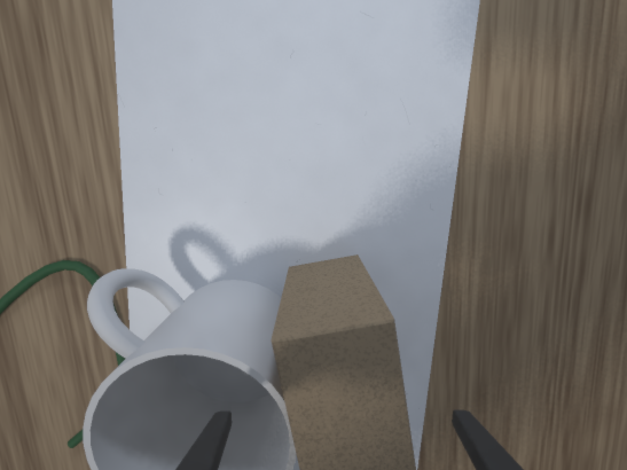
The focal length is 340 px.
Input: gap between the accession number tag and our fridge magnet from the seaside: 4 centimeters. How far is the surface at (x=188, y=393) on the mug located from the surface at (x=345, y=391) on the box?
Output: A string stretched from the surface at (x=188, y=393) on the mug to the surface at (x=345, y=391) on the box would measure 14.3 centimeters.
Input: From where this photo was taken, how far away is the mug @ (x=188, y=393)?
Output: Relative to the camera, the mug @ (x=188, y=393) sits at a depth of 22.1 centimeters.
